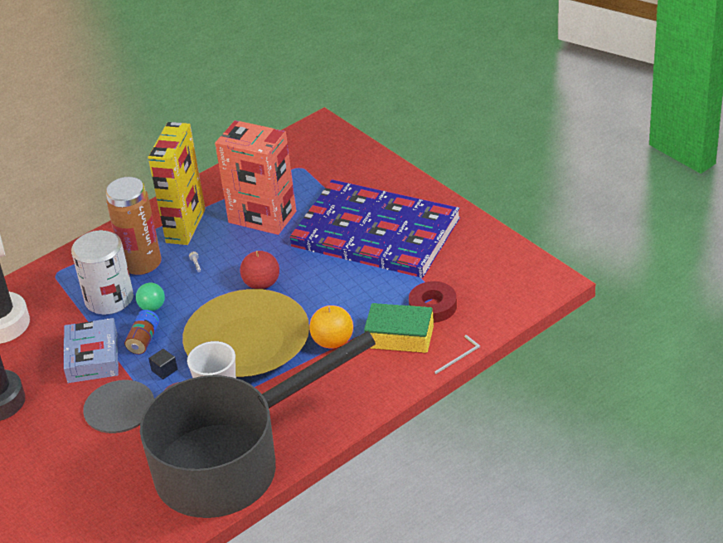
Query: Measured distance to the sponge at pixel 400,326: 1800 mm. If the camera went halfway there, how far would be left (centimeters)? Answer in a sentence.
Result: It works out to 90 centimeters.
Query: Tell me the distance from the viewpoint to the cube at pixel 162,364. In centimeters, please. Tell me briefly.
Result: 179 centimeters.
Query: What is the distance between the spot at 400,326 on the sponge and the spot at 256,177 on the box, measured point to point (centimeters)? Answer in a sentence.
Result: I get 30 centimeters.
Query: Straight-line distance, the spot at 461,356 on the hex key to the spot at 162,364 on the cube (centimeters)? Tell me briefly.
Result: Straight line: 35 centimeters.
